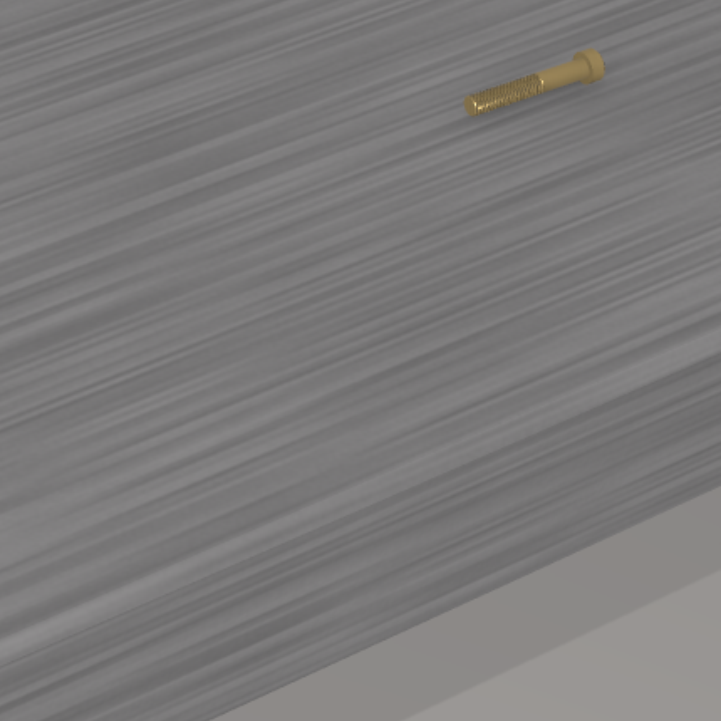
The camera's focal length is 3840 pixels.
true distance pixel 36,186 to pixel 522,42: 76 millimeters.
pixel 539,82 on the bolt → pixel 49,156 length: 68 millimeters.
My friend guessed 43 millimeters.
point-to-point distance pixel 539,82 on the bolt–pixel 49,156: 68 millimeters.
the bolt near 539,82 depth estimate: 521 millimeters.
